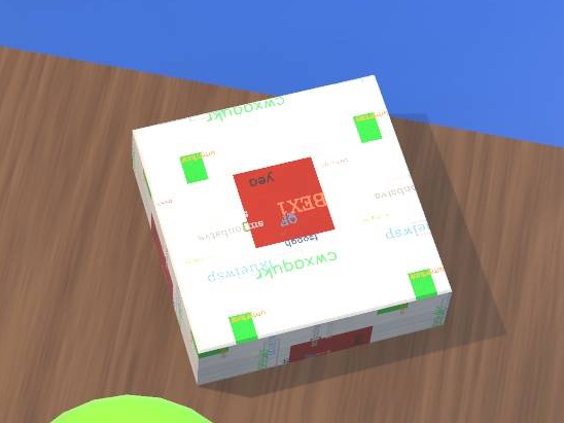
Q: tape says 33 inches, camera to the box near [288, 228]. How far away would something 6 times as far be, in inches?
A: 198 inches
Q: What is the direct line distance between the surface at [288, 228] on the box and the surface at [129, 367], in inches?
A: 3 inches
